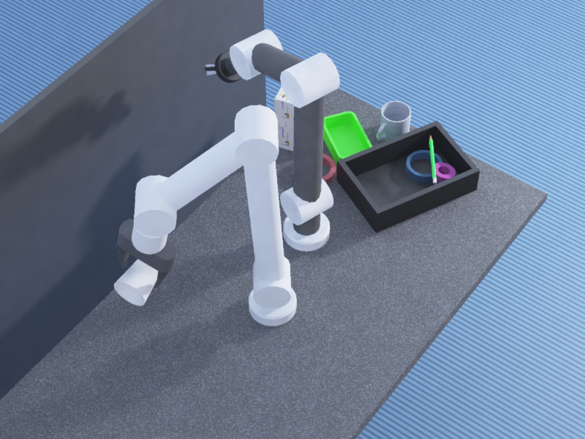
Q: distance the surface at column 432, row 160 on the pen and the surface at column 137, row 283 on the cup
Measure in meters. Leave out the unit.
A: 0.85
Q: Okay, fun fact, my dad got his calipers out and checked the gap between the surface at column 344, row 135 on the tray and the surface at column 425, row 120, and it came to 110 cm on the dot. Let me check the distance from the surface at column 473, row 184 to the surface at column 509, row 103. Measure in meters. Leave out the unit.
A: 1.31
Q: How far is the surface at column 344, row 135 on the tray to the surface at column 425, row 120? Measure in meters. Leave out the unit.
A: 1.1
